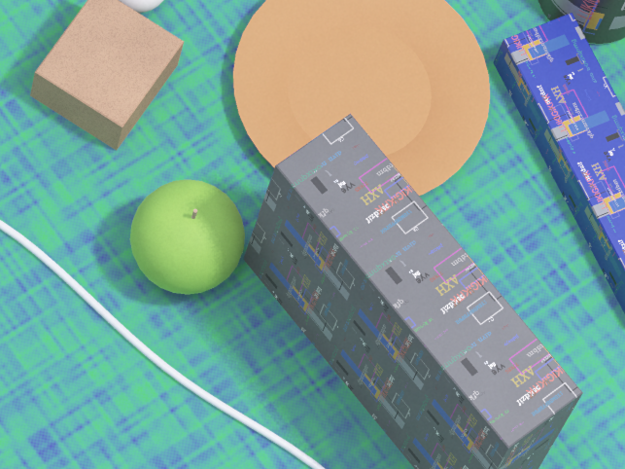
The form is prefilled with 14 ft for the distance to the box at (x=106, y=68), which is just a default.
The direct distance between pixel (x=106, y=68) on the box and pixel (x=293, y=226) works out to 0.6 ft.
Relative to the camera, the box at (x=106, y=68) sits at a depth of 8.5 ft.
